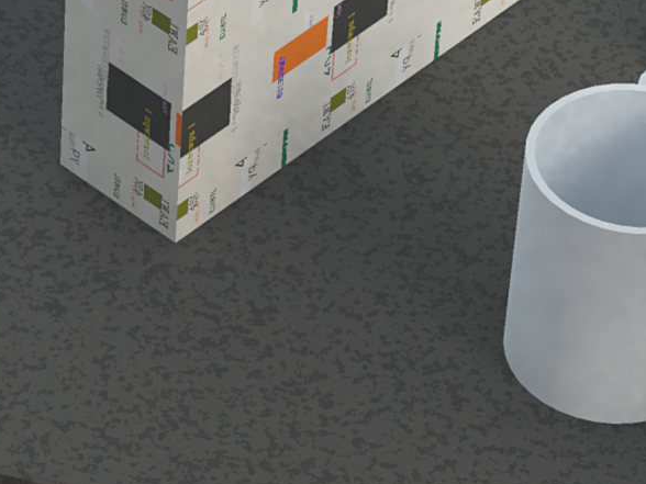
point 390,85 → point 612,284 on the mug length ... 0.18 m
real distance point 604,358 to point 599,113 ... 0.08 m
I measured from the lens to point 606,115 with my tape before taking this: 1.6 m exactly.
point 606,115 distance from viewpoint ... 1.6 m
